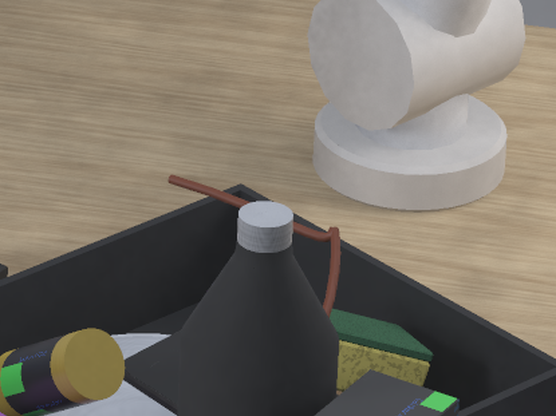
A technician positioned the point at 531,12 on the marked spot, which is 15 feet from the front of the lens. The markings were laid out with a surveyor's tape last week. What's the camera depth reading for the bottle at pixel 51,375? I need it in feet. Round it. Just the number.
8
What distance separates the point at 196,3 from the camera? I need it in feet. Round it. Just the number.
10
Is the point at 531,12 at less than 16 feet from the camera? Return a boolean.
True
